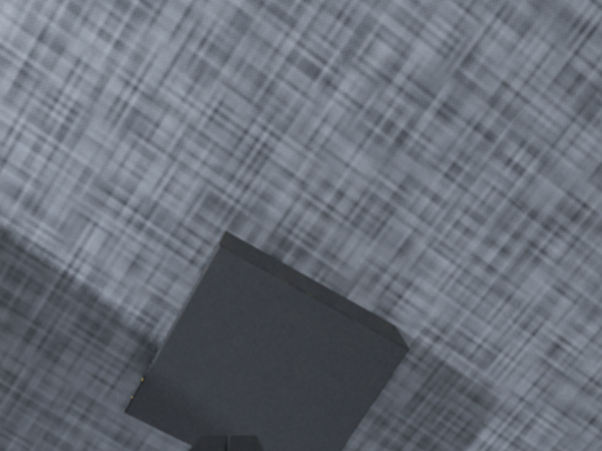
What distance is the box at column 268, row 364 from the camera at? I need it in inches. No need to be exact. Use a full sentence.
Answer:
The camera is separated from the box at column 268, row 364 by 8 in.
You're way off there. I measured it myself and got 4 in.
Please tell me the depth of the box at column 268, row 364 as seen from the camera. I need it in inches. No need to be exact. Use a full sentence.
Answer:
Relative to the camera, the box at column 268, row 364 sits at a depth of 4 in.
